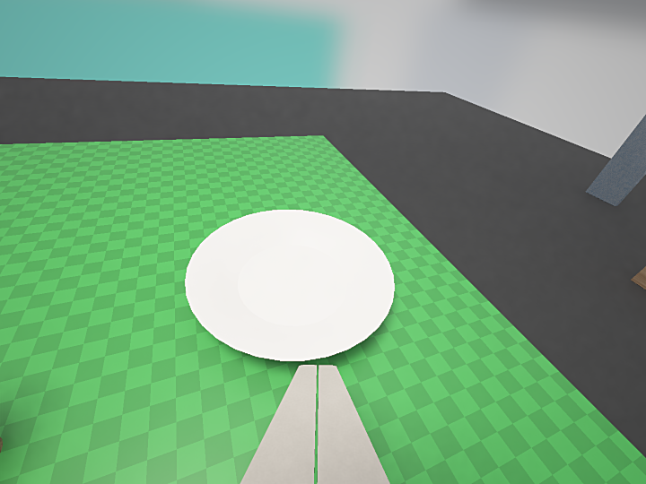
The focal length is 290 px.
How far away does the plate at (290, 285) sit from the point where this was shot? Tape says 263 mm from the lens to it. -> The plate at (290, 285) sits 263 mm from the camera.
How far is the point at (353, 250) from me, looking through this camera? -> The camera is separated from the point at (353, 250) by 296 mm.
